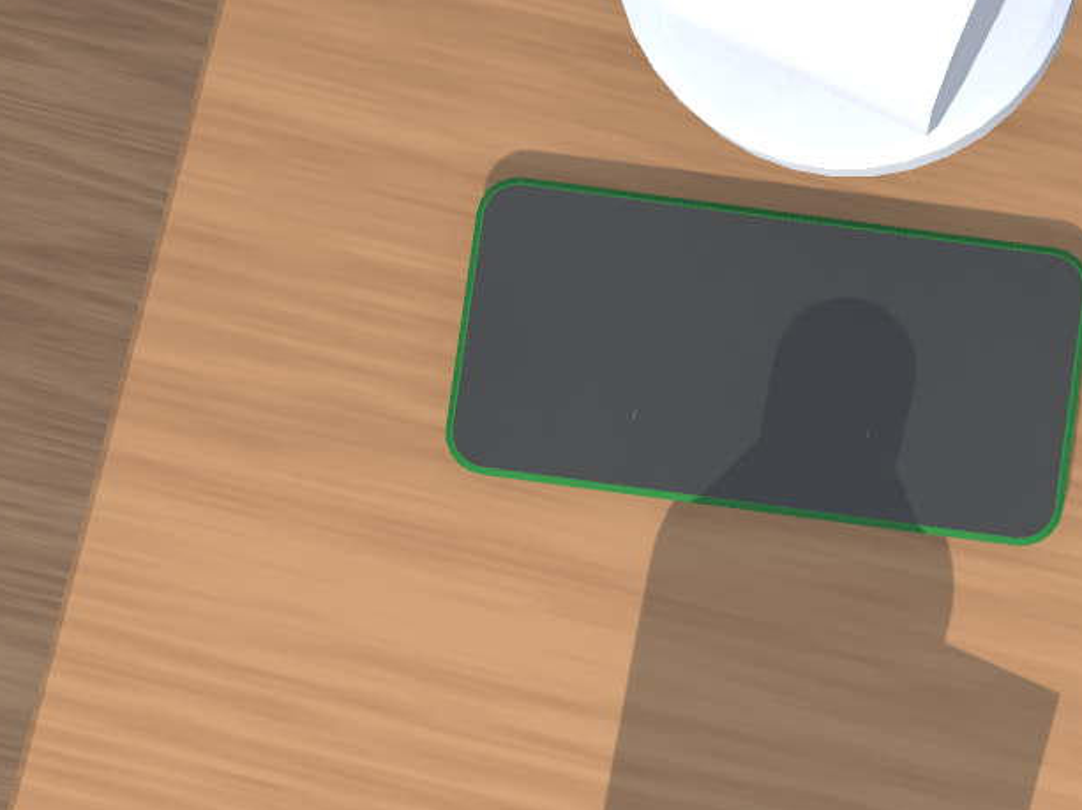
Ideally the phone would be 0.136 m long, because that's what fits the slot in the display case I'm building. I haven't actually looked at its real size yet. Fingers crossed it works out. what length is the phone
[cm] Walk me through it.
Distance ~ 93.9 cm
Opposite edges: (462, 320), (1076, 402)
Apparent size = sqrt((1076 - 462)**2 + (402 - 320)**2) = 619 px
Focal length ~ 3860 px
Real size = distance * apparent size / focal length = 93.9 * 619 / 3860 = 15.1 cm
